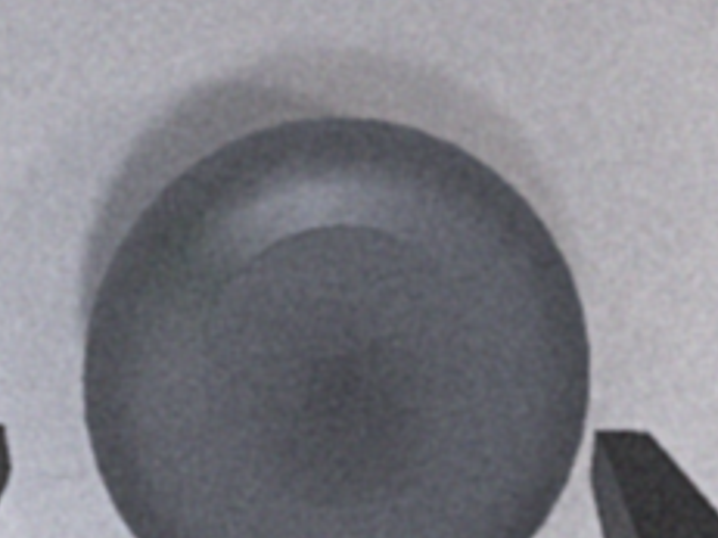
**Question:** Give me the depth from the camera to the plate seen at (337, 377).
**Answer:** roughly 40.8 cm

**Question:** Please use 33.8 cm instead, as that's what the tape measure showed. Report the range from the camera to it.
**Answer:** 33.8 cm

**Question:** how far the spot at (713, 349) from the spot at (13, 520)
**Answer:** roughly 25.3 cm

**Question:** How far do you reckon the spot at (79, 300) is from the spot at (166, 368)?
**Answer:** roughly 4.1 cm

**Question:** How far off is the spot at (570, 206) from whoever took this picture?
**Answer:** roughly 34.4 cm

